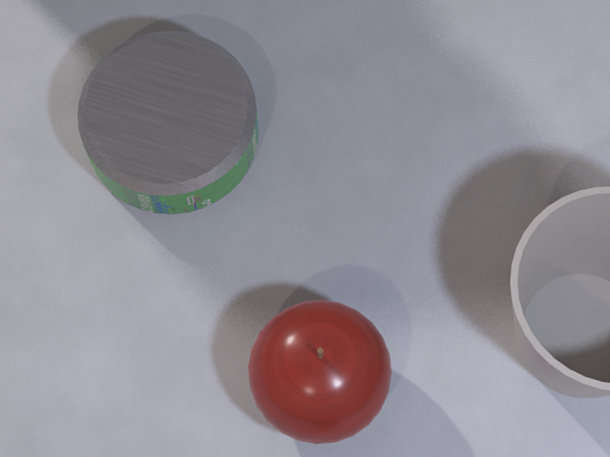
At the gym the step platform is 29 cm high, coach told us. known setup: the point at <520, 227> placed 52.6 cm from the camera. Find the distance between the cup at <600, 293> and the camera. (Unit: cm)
51.4 centimeters from the camera.

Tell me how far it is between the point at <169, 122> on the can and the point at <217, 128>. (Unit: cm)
It comes to 1.9 centimeters.

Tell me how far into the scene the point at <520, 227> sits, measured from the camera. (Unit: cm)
From what you told me, 52.6 centimeters.

